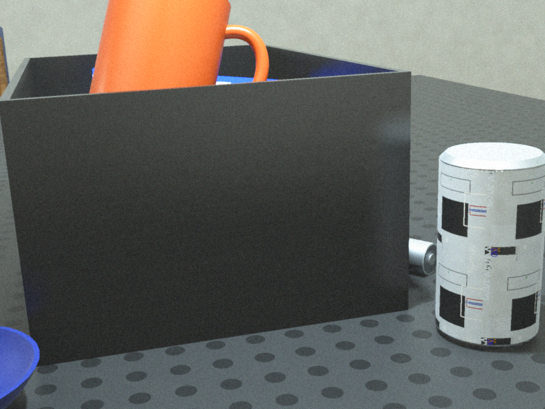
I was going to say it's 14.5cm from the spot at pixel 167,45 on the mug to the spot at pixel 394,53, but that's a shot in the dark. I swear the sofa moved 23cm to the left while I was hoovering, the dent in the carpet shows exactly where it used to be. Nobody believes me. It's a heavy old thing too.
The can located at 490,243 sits 45.3cm from the camera.
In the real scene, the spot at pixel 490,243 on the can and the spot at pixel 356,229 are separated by 9.4cm, point to point.
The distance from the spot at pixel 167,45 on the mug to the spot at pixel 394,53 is 375.6cm.
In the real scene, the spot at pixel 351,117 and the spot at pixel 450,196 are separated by 8.3cm, point to point.
